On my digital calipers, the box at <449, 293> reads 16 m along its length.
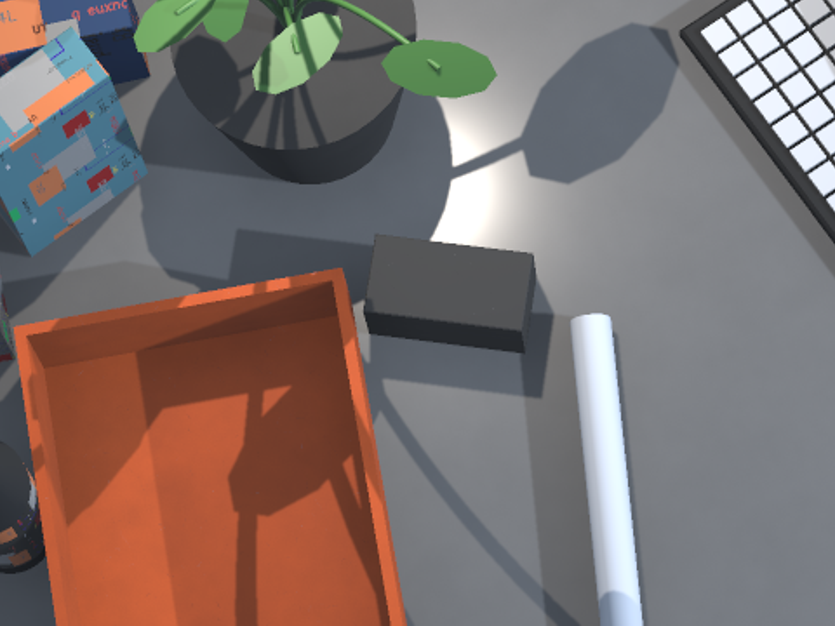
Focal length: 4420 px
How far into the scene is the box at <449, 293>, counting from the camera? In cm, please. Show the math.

16 m can't be right, so I'll go by the picture.
Actual span ≈ 9.9 cm
Opposite edges: (368, 283), (530, 303)
Span in the image = √((530 - 368)² + (303 - 283)²) = 163 px
Depth = focal length × actual span / span in the image = 4420 × 9.9 / 163 = 268.5 cm
